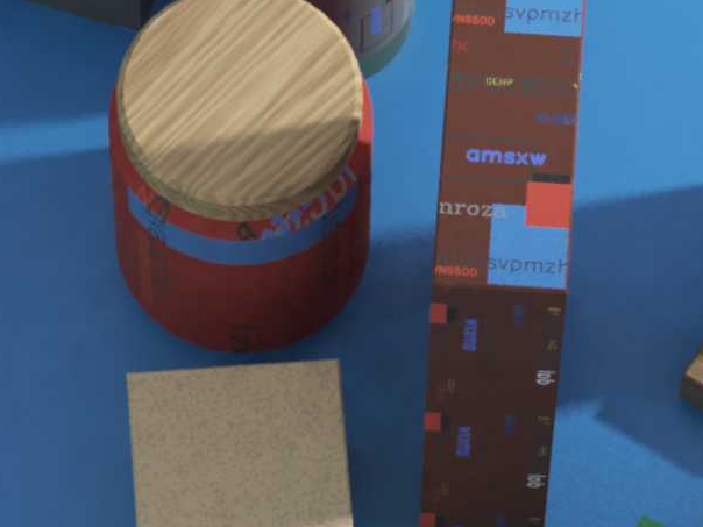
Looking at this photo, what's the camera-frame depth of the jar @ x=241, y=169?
1.75 meters.
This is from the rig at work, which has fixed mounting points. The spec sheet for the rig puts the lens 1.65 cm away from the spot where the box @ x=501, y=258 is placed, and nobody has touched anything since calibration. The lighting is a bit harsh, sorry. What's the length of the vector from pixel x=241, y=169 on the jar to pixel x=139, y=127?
0.03 meters.
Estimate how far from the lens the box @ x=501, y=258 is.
About 1.65 meters, going by the photo. Is 1.65 cm a typo?
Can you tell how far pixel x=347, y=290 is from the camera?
1.83 meters.
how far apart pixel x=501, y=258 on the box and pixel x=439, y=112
0.23 meters.
